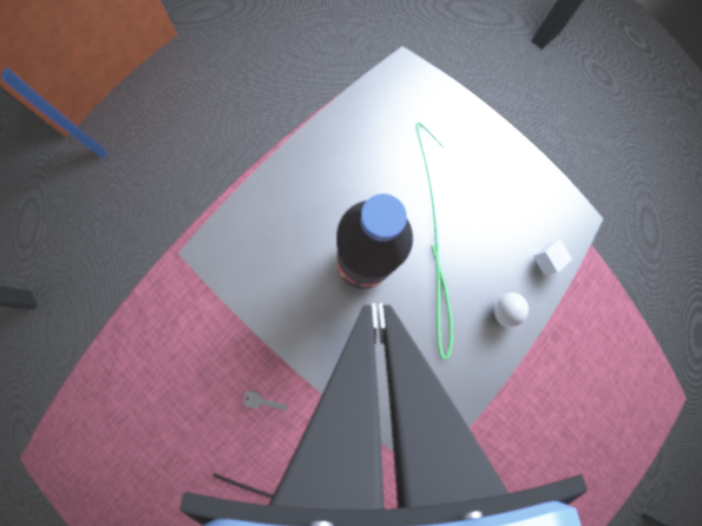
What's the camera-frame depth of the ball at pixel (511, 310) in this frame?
approx. 35.6 centimeters
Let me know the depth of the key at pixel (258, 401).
approx. 36.4 centimeters
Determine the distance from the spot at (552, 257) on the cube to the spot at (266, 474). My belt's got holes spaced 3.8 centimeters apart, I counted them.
approx. 46 centimeters
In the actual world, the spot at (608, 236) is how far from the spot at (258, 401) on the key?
approx. 170.5 centimeters
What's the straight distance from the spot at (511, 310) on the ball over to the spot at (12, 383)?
approx. 225.1 centimeters
